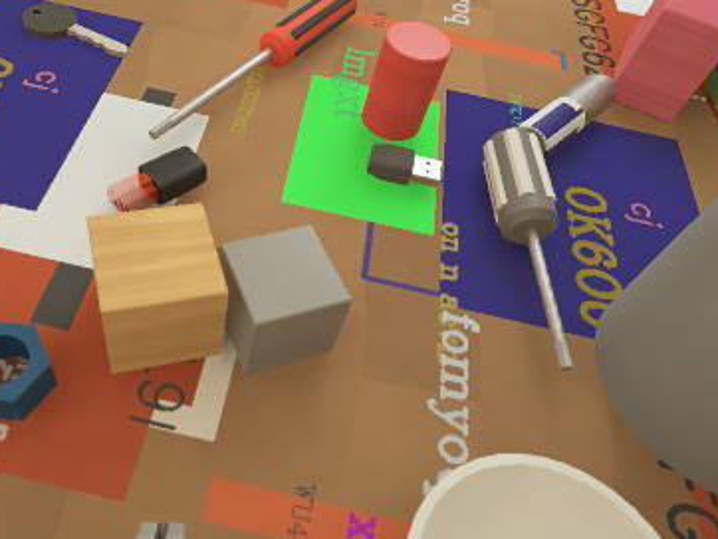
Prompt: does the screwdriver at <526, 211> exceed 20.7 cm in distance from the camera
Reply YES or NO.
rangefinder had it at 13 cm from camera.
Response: NO

